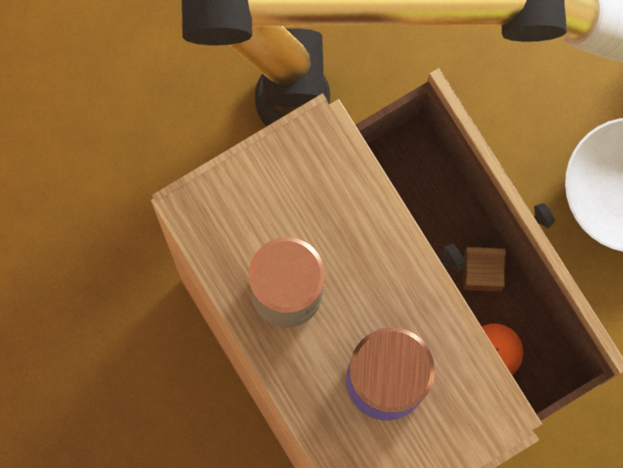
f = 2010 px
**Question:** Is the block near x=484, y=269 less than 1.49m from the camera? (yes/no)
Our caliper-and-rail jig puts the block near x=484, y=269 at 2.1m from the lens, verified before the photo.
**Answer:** No.

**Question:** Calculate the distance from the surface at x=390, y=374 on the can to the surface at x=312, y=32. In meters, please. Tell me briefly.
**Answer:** 0.65m

